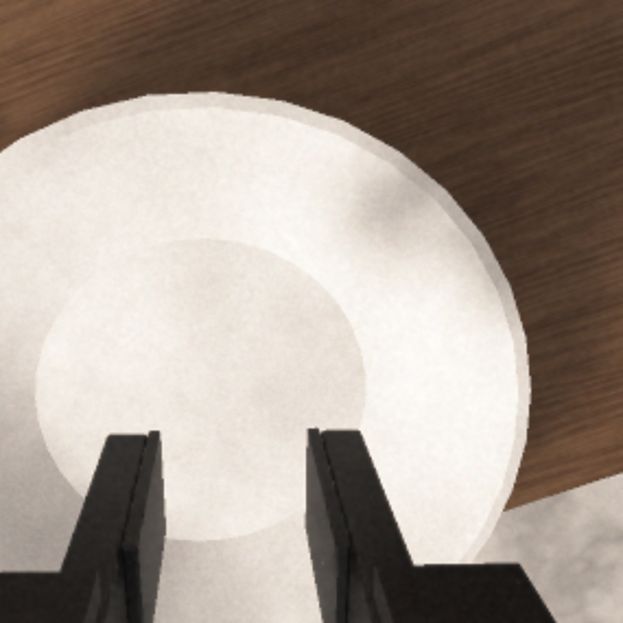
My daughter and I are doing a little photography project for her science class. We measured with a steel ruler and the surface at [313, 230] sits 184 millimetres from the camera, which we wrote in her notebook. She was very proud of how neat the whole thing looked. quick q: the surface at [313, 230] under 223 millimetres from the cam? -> yes
